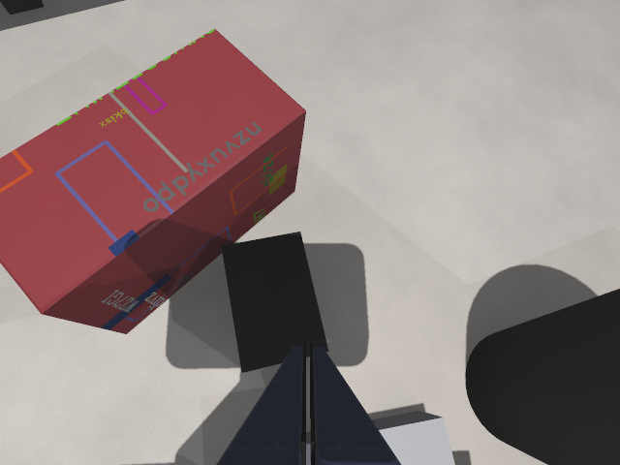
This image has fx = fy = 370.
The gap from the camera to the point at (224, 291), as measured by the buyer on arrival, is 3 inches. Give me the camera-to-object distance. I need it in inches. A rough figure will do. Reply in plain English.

The range from the camera to the point at (224, 291) is 3 inches.

